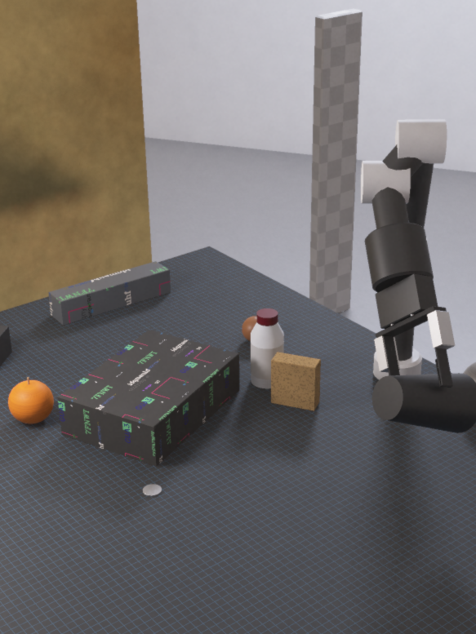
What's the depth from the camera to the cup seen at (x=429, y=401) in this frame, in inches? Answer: 47 inches from the camera.
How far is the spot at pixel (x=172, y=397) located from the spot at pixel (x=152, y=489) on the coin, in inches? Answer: About 5.4 inches, straight-line.
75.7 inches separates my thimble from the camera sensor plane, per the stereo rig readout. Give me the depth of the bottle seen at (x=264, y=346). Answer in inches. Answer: I'd estimate 58.8 inches.
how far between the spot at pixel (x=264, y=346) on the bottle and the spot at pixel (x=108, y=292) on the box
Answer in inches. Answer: Just about 14.1 inches.
